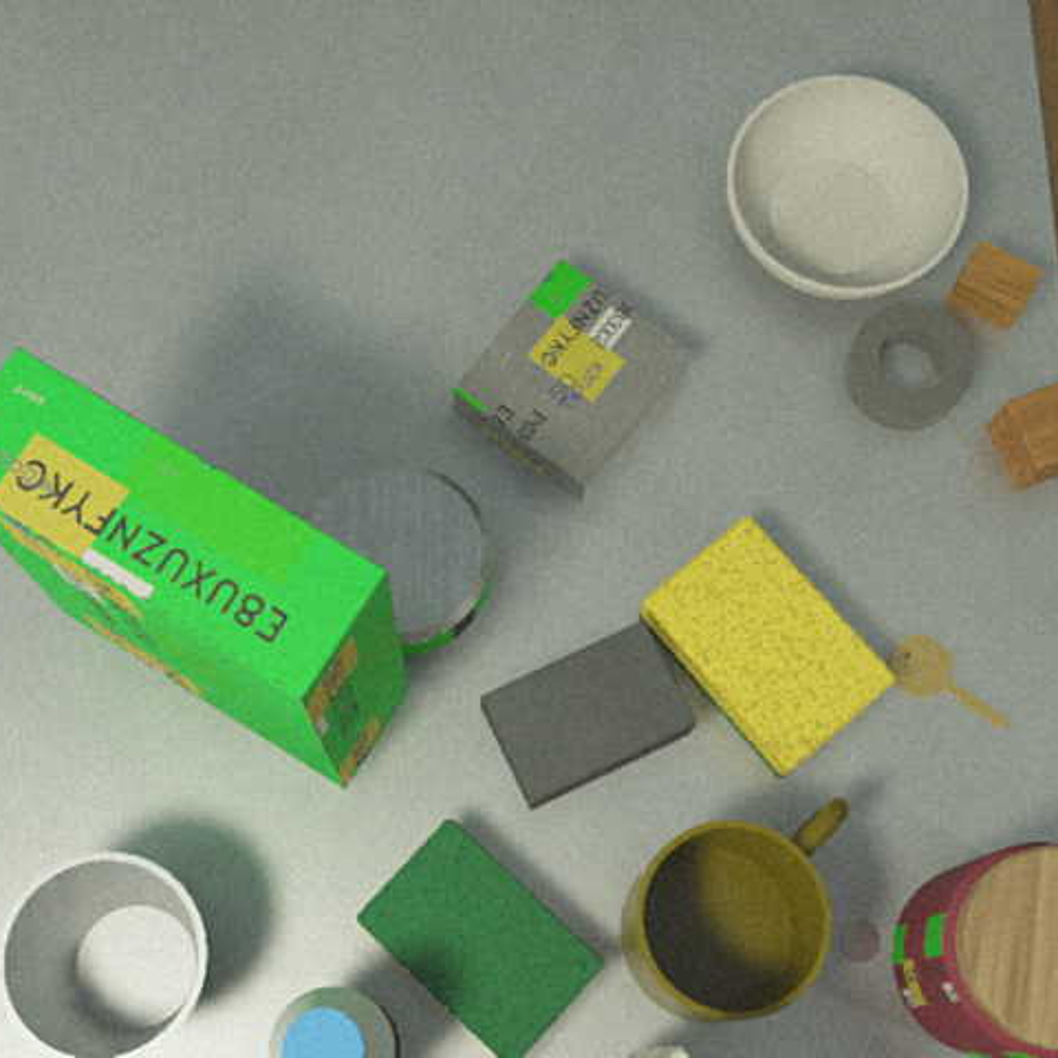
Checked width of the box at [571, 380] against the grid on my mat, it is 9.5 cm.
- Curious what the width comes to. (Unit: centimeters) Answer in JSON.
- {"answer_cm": 9.5}
